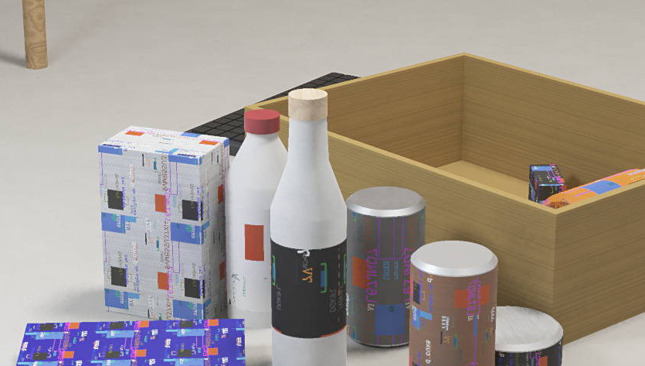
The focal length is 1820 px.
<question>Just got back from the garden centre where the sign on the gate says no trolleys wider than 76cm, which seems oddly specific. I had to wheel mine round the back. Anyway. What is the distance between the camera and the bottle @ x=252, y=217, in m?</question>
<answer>Around 1.52 m</answer>
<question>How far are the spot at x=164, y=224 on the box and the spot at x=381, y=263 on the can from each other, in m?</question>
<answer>Around 0.19 m</answer>
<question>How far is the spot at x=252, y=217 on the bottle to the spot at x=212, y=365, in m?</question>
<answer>Around 0.15 m</answer>
